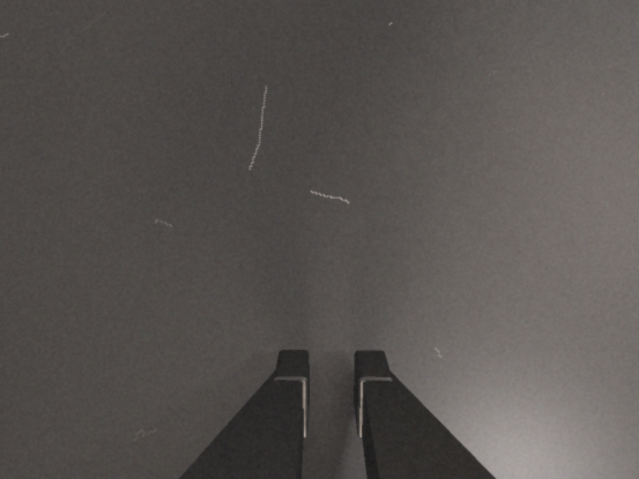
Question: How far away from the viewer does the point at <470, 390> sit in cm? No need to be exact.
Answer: 13 centimetres

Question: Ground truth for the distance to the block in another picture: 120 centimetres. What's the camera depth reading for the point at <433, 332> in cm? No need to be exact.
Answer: 14 centimetres

